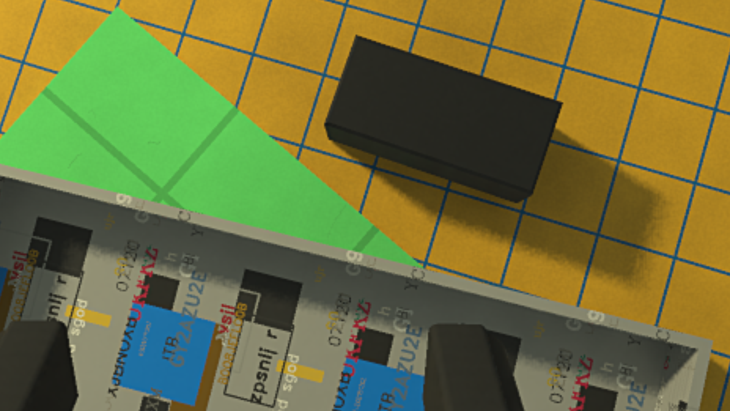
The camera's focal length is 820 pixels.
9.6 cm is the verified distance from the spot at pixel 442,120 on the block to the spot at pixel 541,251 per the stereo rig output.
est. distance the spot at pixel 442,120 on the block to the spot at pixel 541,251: 9.6 cm
